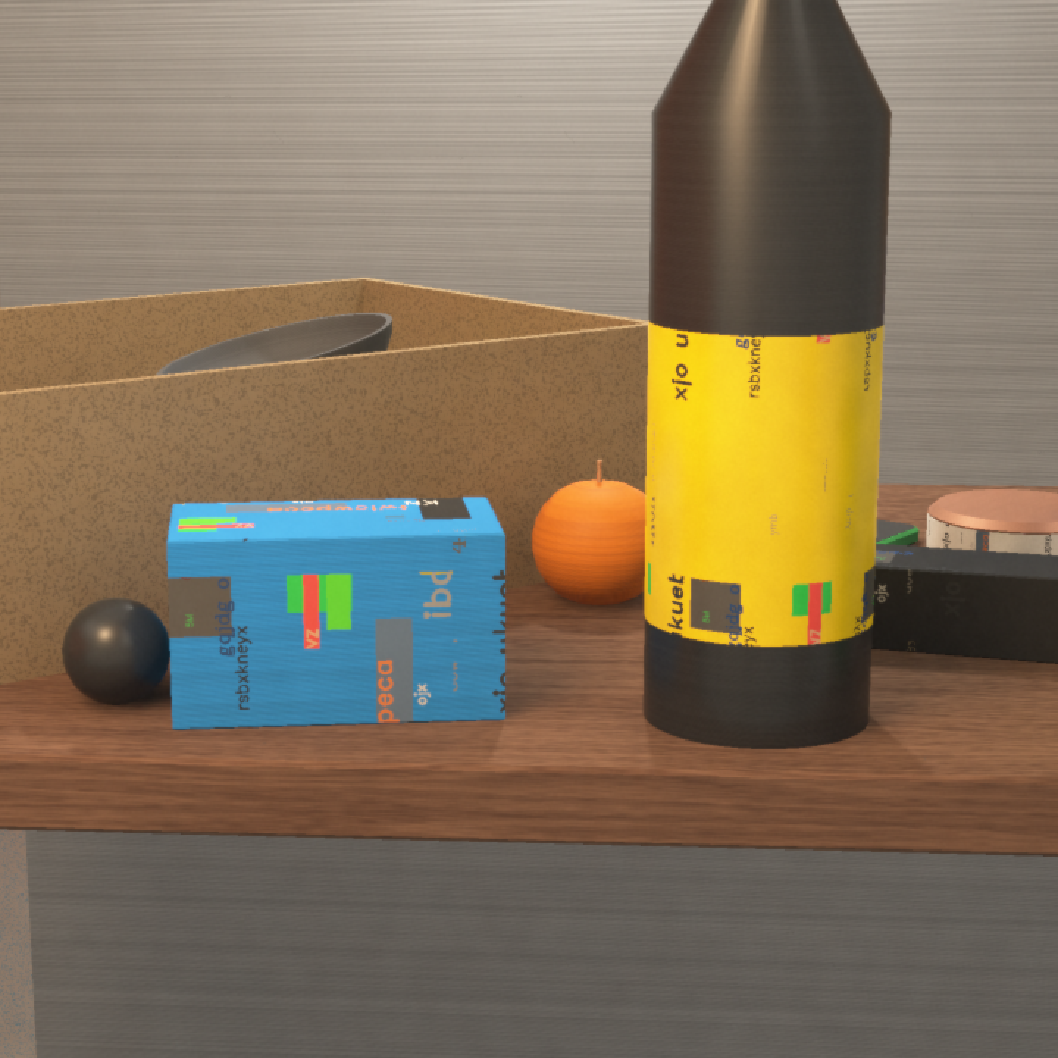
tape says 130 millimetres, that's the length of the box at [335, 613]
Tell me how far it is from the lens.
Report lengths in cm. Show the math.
Actual span ≈ 13.0 cm (from the question)
Endpoints: (170, 617), (505, 607)
Span in the image = √((505 − 170)² + (617 − 607)²) = 335 px
Focal length ≈ 2270 px
Depth = focal length × actual span ÷ span in the image = 2270 × 13.0 ÷ 335 = 88.1 cm
